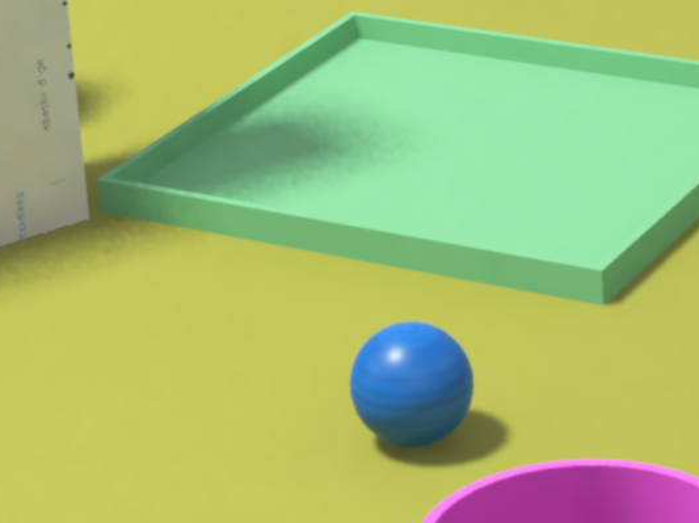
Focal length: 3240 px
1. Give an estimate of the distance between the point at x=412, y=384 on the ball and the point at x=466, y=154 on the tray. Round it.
25 cm.
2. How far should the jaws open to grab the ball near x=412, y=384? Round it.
4 cm.
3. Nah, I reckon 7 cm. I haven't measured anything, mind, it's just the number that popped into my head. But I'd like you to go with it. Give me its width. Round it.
4 cm.
